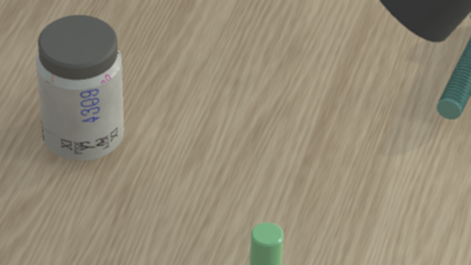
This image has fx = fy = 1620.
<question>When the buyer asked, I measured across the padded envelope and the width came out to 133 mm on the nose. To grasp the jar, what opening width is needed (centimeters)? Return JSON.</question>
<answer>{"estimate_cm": 5.9}</answer>
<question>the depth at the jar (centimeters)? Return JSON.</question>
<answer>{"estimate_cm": 113.2}</answer>
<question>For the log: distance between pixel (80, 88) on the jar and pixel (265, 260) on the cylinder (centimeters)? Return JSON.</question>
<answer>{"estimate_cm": 18.4}</answer>
